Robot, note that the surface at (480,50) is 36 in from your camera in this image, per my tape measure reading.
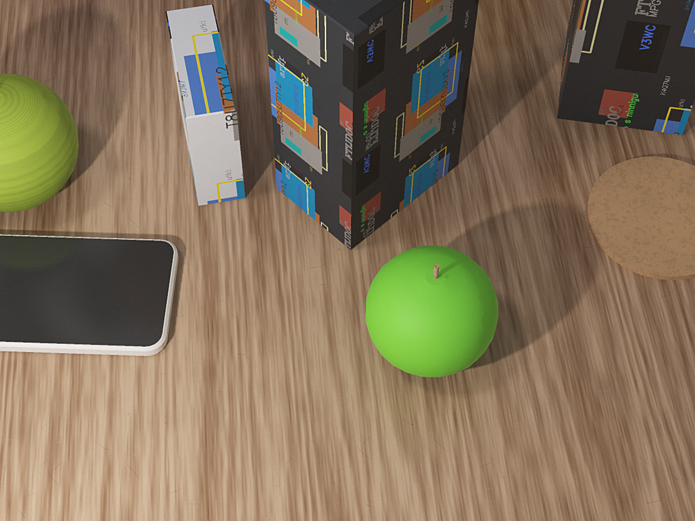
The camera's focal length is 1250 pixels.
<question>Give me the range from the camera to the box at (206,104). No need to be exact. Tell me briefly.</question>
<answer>30 in from the camera.</answer>
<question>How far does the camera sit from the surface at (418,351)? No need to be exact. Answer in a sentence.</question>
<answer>It's 28 in away.</answer>
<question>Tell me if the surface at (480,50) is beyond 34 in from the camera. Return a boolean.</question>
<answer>True</answer>
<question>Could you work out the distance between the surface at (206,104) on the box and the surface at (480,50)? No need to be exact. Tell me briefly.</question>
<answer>Straight line: 10 in.</answer>
